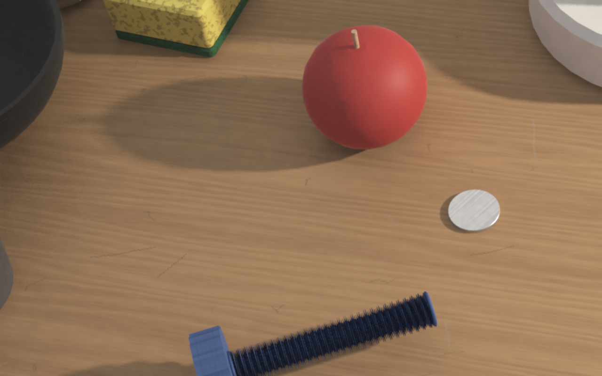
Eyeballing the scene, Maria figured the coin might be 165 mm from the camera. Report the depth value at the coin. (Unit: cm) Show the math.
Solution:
Actual span ~ 2.4 cm
Edge pixels: (448, 213), (499, 208)
Apparent span = sqrt((499 - 448)**2 + (213 - 208)**2) = 51 px
Focal length ~ 1290 px
Distance = focal length * actual span / apparent span = 1290 * 2.4 / 51 = 60.7 cm
